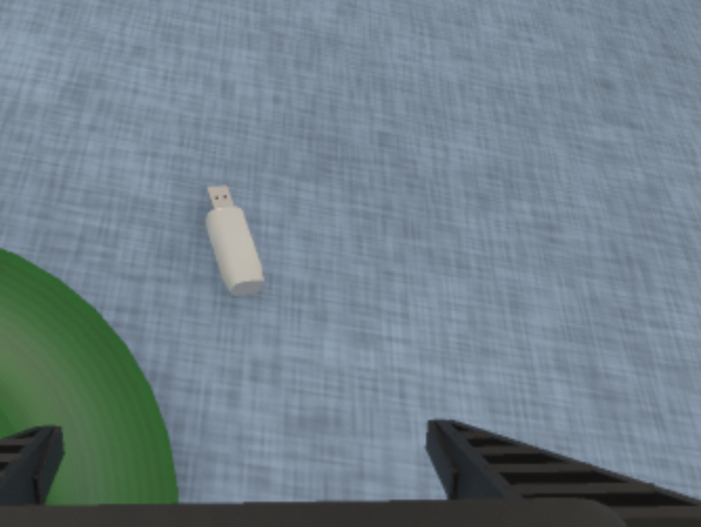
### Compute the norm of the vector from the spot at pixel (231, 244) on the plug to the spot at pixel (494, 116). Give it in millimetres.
172 mm.

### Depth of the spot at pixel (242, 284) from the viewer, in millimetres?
259 mm.

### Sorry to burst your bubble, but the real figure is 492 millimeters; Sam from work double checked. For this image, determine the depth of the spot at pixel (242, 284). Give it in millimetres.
492 mm.

